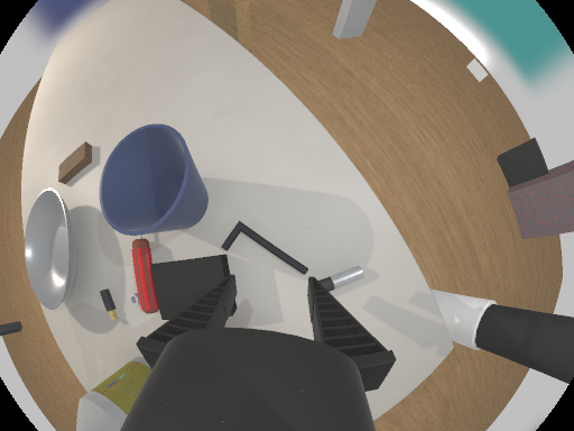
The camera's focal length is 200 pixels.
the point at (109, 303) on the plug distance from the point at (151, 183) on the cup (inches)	6.3
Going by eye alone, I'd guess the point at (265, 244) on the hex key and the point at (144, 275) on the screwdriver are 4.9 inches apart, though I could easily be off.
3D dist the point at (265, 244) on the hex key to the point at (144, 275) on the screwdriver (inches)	5.2
